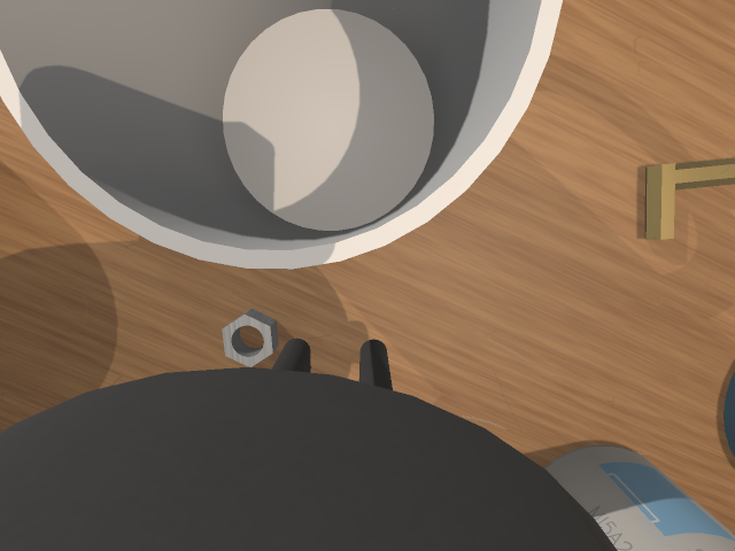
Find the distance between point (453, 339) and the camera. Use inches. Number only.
6.3
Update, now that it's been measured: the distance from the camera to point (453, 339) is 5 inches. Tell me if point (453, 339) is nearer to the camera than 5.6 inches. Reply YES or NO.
YES.
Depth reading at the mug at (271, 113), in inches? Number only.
4.5
